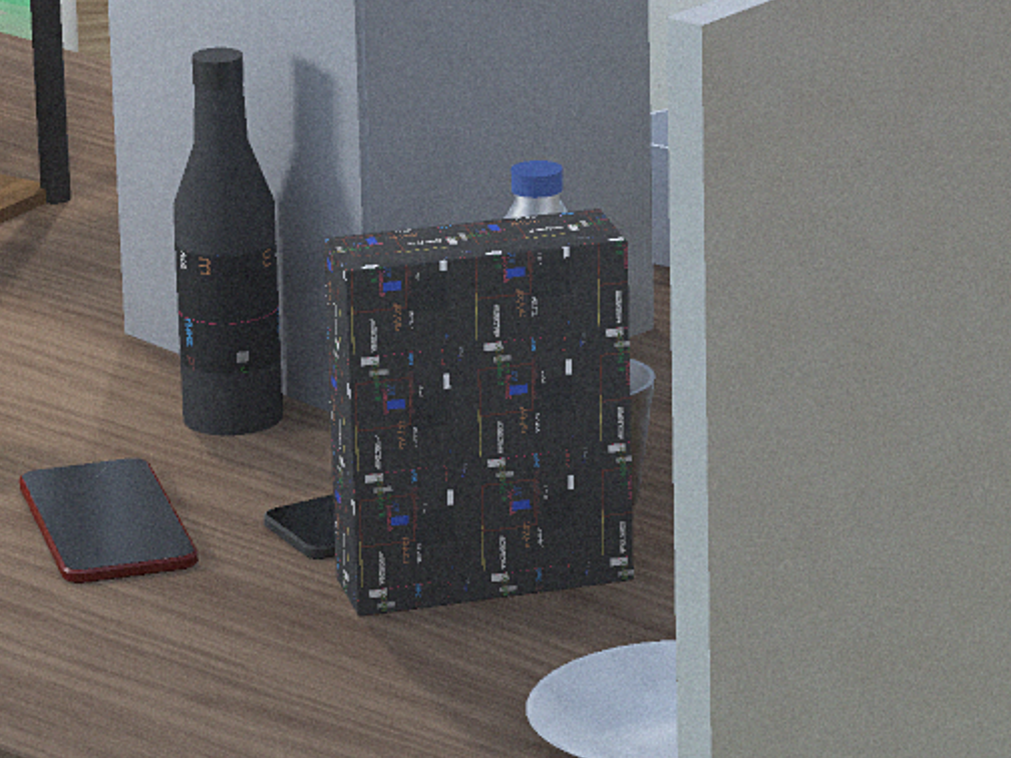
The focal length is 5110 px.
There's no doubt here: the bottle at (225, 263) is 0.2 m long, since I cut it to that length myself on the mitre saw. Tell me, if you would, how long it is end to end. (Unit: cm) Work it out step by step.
Physical size ≈ 20.0 cm (as stated)
No estimate is needed, so the answer is 20.0 cm.
